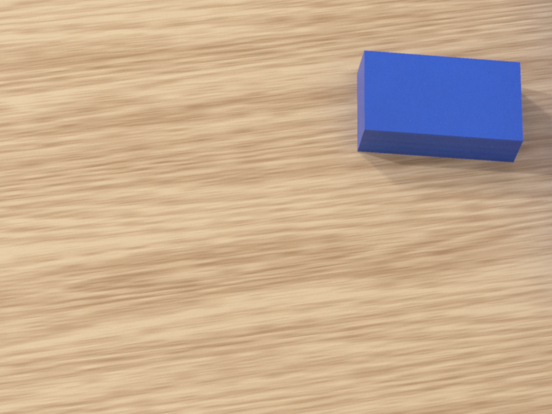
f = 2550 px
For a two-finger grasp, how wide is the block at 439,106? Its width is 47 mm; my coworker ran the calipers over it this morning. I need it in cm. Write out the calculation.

True size = 4.7 cm (from the question)
Answer: 4.7 cm
